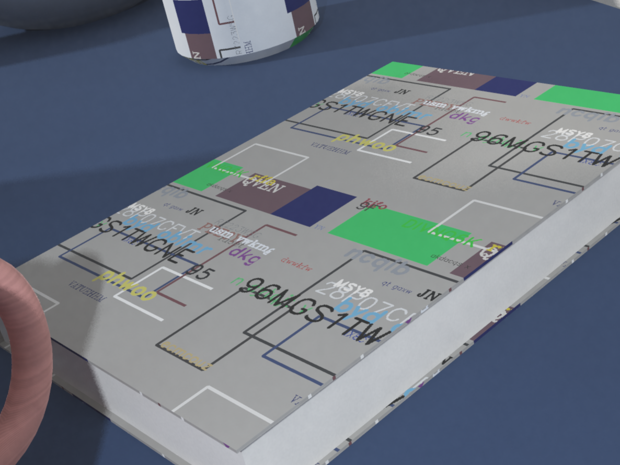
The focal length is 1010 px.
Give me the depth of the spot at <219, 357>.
approximately 256 mm
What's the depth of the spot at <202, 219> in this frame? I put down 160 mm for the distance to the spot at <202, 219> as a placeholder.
approximately 328 mm
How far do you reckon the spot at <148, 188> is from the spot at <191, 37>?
approximately 142 mm
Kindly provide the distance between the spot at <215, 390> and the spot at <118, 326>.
approximately 48 mm
